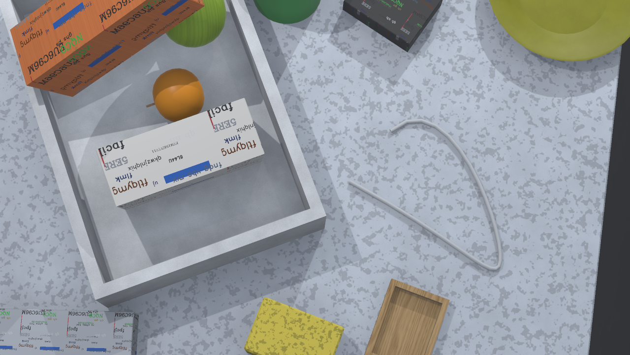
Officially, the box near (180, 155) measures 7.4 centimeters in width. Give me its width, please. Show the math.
Actual size = 7.4 cm (from the question)
No estimate is needed, so the answer is 7.4 cm.
